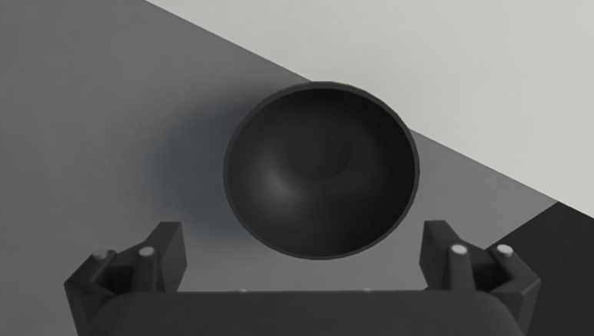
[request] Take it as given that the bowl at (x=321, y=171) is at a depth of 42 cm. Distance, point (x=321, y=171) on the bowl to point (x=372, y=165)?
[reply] 5 cm
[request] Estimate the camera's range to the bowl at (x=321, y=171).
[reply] 42 cm
